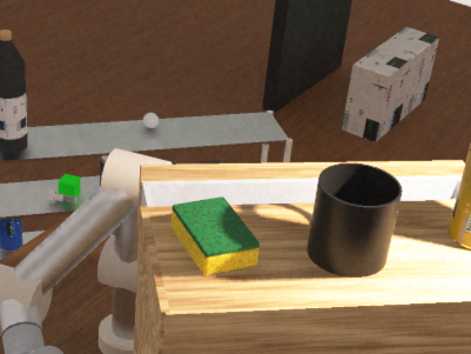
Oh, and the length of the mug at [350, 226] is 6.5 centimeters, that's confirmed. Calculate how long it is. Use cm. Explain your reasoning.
True size = 6.5 cm, as given
There's nothing to calculate: the length is 6.5 cm.
